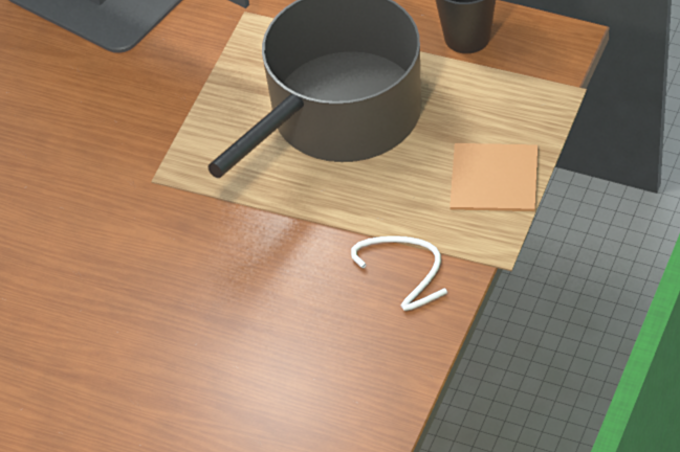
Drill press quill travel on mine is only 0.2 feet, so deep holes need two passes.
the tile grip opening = 0.3 feet
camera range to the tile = 9.5 feet
